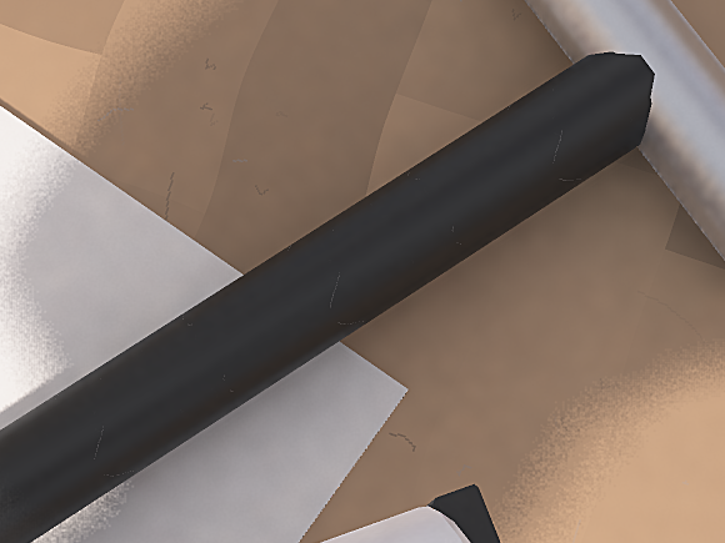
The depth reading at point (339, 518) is 346 mm.
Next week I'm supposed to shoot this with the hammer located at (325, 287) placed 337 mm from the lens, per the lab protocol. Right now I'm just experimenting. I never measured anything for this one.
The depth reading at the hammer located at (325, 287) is 334 mm.
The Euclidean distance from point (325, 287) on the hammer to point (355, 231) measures 15 mm.
